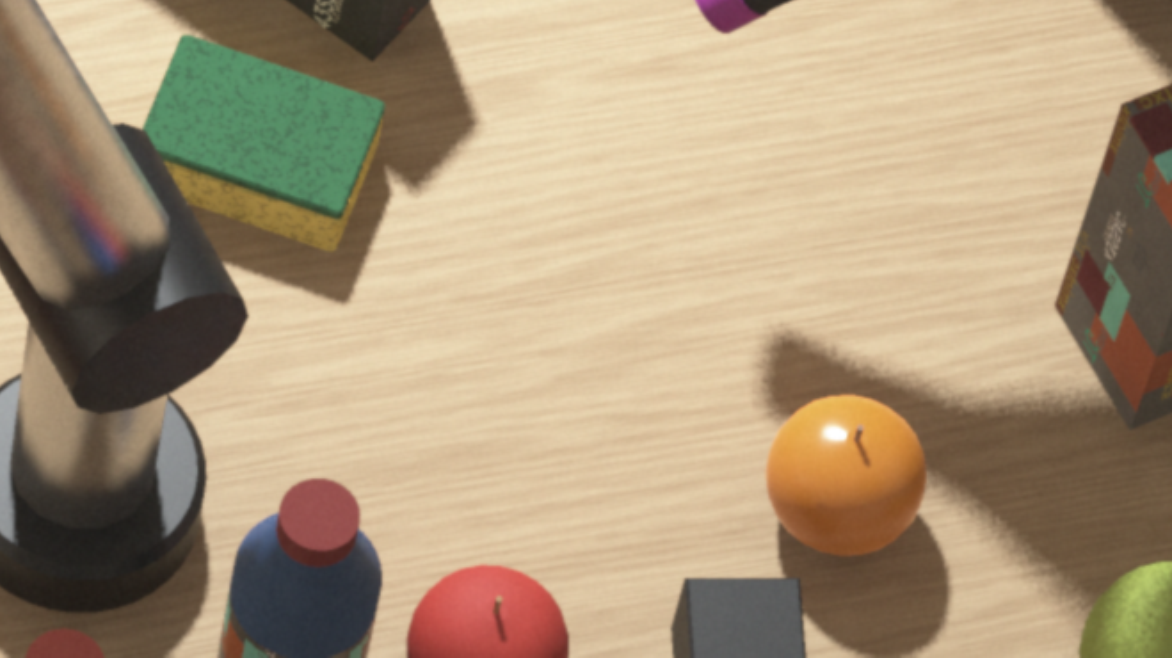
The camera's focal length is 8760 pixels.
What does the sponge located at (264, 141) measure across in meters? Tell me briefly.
The sponge located at (264, 141): about 0.06 m.

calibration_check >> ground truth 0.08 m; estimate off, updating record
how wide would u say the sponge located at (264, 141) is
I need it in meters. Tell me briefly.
0.08 m, as you mentioned.

